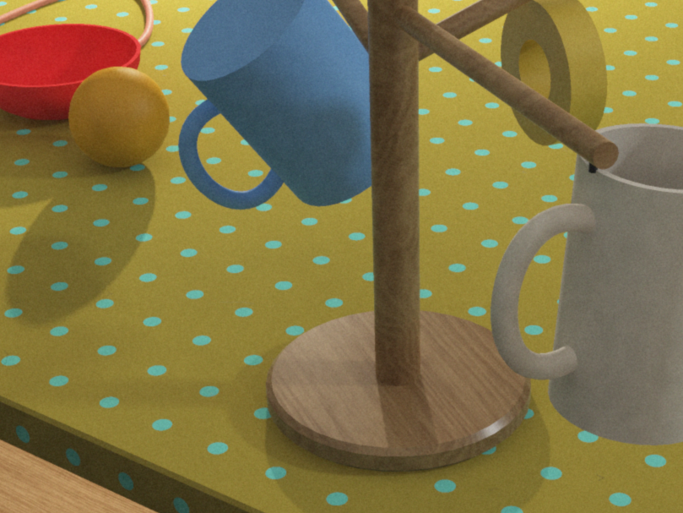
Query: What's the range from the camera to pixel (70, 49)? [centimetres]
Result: 119.2
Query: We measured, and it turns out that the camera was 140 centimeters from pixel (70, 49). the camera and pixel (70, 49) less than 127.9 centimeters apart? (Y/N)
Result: N
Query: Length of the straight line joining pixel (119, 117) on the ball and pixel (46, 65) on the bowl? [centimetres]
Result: 23.2
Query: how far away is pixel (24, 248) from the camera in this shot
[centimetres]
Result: 112.7
